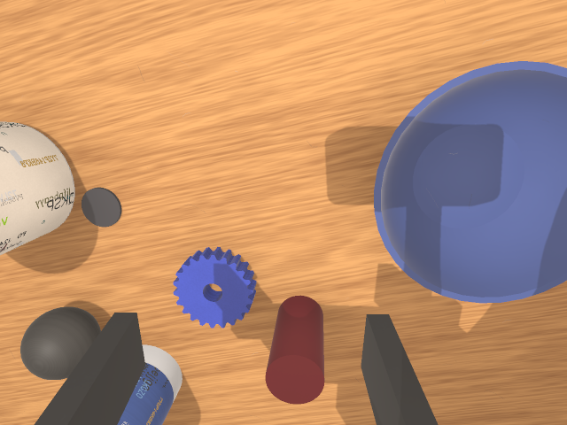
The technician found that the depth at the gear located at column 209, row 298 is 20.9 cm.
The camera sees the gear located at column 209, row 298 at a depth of 20.9 cm.
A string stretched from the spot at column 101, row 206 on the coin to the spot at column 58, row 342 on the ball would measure 7.8 cm.
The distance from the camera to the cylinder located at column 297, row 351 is 16.5 cm.
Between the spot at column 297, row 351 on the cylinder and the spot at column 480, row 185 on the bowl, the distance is 12.3 cm.
